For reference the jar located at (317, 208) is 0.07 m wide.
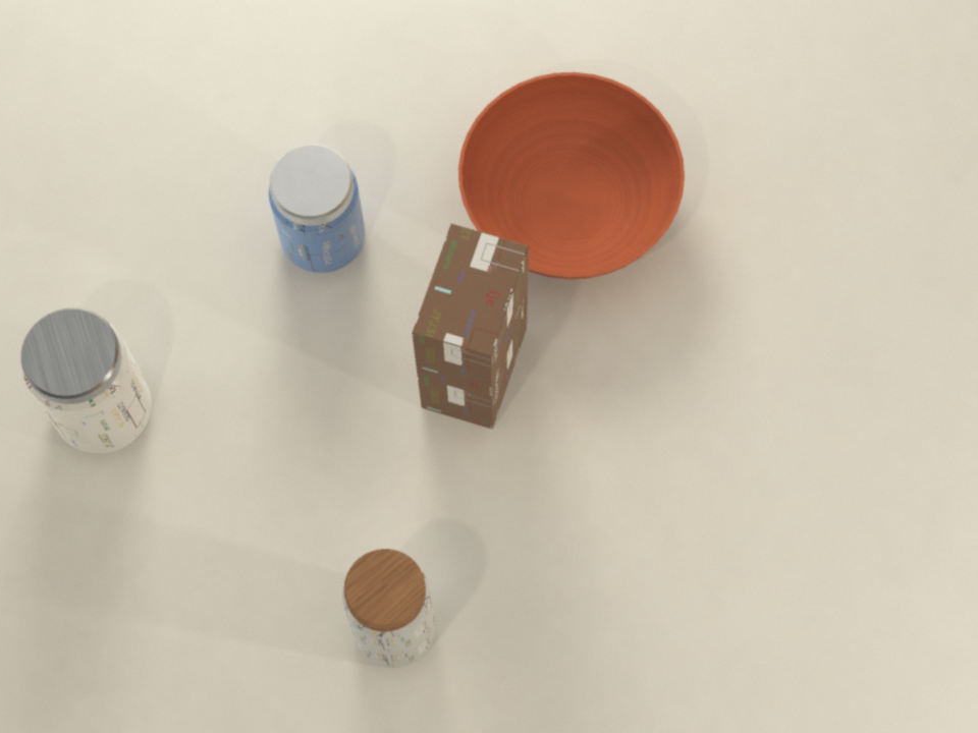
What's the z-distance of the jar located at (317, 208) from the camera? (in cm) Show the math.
Real size = 7.0 cm (from the question)
Edges: (274, 218), (358, 197)
Size in the image = sqrt((358 - 274)^2 + (218 - 197)^2) = 87 px
Focal length ≈ 1960 px
Distance = focal length * real size / size in the image = 1960 * 7.0 / 87 = 157.7 cm
